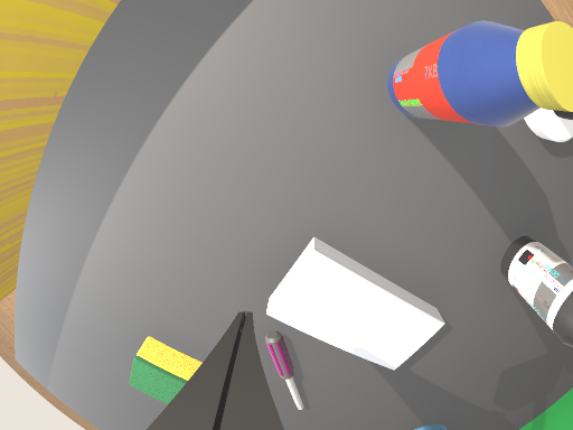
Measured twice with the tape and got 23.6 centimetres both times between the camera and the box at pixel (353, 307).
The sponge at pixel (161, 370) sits 27.2 centimetres from the camera.
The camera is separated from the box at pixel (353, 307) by 23.6 centimetres.
